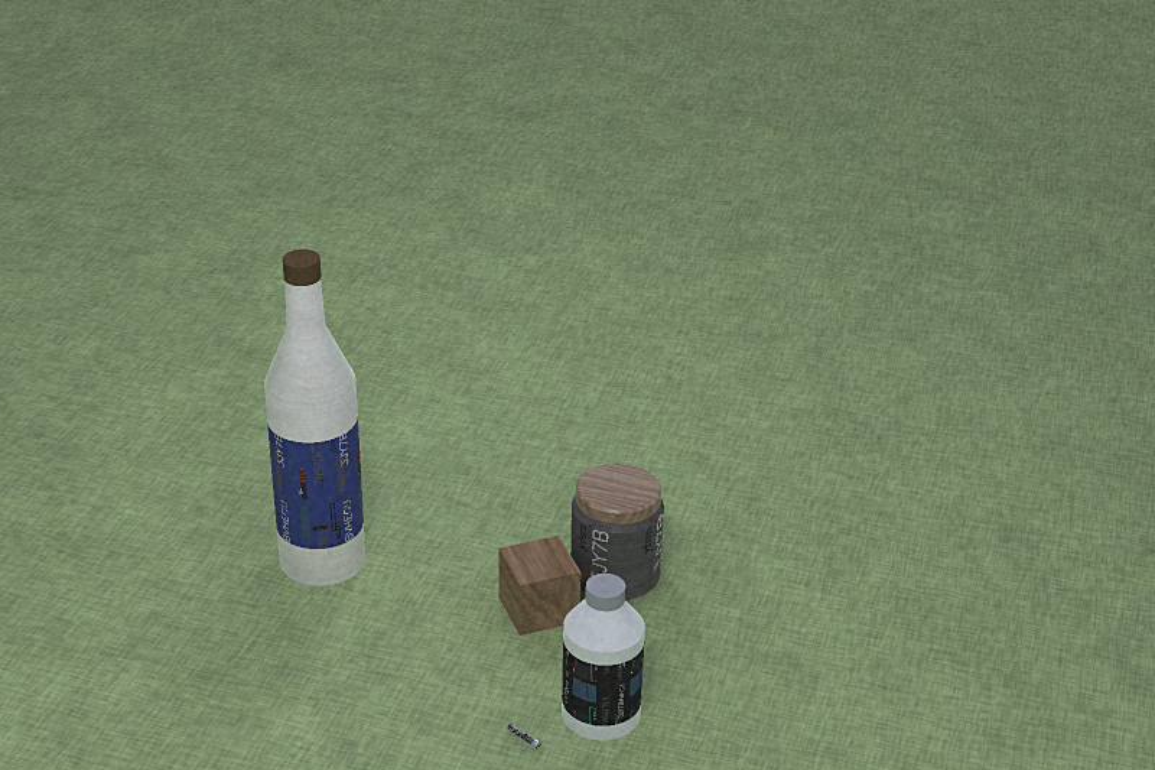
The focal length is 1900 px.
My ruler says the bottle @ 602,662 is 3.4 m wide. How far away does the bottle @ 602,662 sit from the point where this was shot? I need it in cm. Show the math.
3.4 m can't be right, so I'll go by the picture.
Physical size ≈ 6.0 cm
Opposite edges: (564, 655), (643, 657)
Apparent size = √((643 − 564)² + (657 − 655)²) = 79 px
Depth = focal length × physical size ÷ apparent size = 1900 × 6.0 ÷ 79 = 144.3 cm
